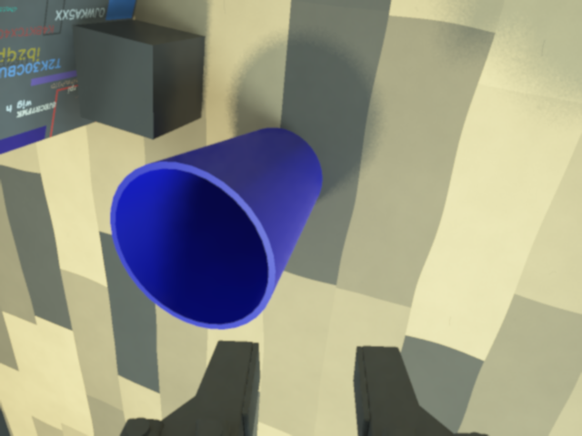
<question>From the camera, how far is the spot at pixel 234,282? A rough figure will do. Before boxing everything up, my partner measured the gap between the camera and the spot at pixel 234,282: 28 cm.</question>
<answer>28 cm</answer>
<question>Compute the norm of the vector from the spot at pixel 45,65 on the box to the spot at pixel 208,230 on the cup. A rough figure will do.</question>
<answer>approx. 14 cm</answer>
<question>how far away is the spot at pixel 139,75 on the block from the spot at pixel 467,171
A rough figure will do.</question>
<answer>approx. 21 cm</answer>
